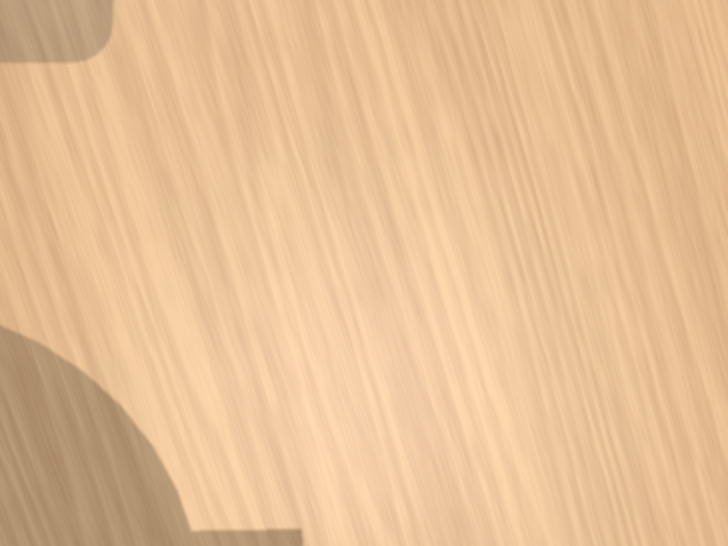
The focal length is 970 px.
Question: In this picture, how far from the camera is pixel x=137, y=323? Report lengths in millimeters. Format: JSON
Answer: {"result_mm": 173}

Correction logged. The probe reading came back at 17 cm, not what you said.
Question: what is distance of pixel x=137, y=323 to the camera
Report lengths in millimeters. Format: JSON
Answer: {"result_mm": 170}

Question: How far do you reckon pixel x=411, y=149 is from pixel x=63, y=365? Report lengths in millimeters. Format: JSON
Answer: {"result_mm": 73}

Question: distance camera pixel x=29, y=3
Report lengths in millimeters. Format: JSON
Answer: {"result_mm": 164}

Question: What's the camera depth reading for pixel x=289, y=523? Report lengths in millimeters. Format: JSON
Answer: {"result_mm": 177}

